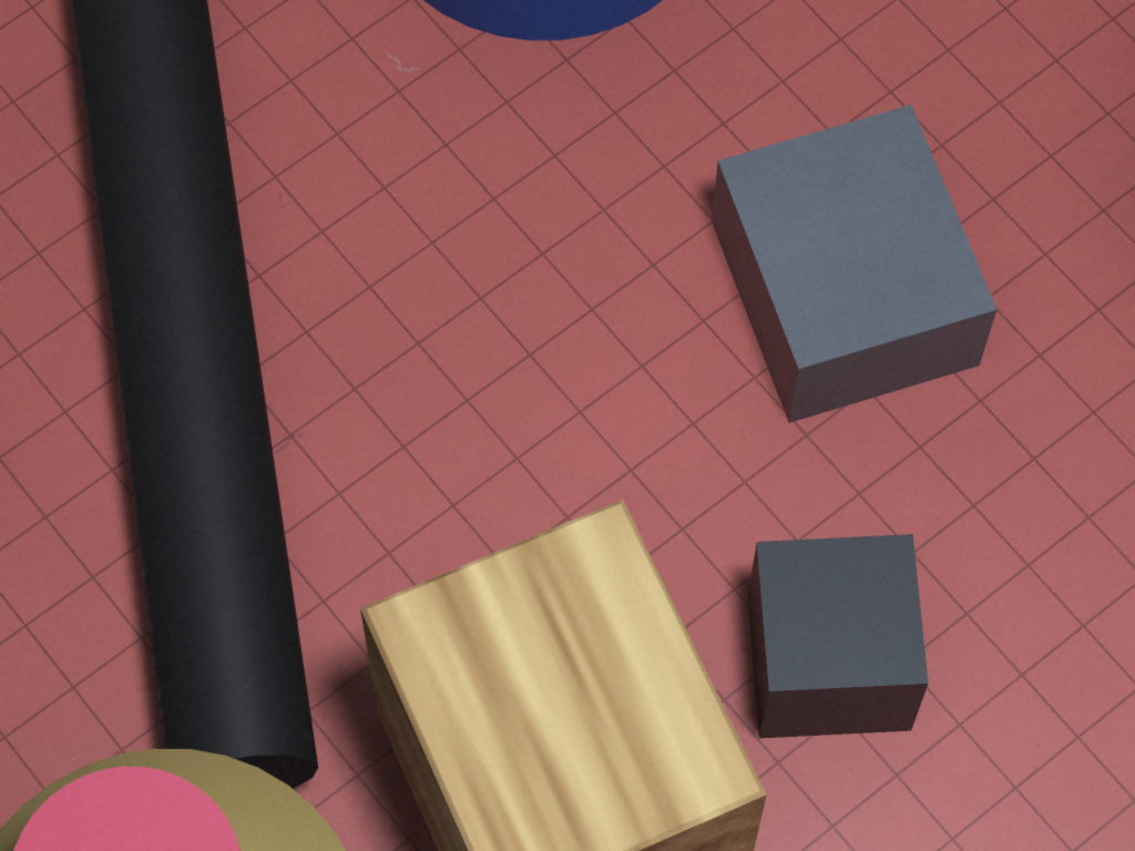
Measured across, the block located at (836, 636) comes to 0.03 m.
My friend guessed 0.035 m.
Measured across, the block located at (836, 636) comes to 0.03 m.
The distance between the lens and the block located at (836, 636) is 0.522 m.
